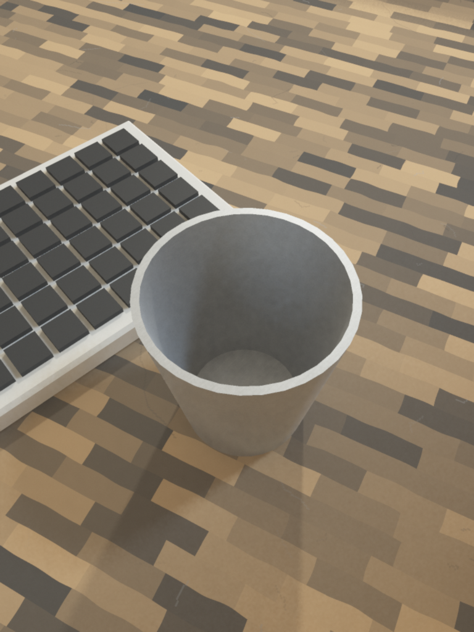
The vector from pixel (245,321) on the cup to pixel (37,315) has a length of 9.8 cm.
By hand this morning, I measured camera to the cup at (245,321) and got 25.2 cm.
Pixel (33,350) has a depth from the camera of 25.2 cm.
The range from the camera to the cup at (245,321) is 25.2 cm.
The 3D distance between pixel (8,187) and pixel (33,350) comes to 11 cm.
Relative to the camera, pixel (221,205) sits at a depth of 30.7 cm.
